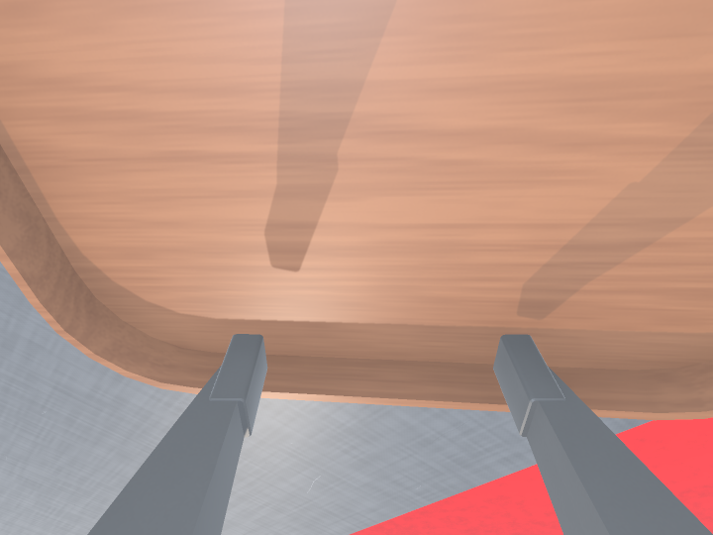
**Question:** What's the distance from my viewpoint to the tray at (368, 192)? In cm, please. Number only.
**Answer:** 12.5

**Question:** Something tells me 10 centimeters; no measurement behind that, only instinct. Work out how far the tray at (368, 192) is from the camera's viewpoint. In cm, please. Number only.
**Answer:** 12.5

